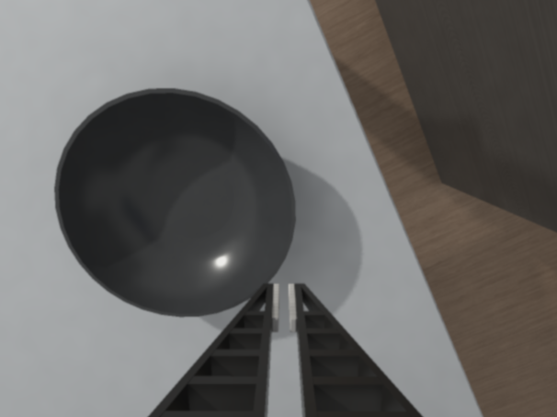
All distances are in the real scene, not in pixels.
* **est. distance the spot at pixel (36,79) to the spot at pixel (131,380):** 30.1 centimetres
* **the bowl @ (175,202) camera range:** 28.1 centimetres
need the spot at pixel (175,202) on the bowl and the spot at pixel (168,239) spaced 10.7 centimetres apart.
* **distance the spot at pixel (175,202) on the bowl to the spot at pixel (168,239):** 3.5 centimetres
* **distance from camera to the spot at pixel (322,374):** 9.1 centimetres
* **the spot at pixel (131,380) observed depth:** 34.2 centimetres
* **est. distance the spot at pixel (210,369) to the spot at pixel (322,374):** 3.2 centimetres
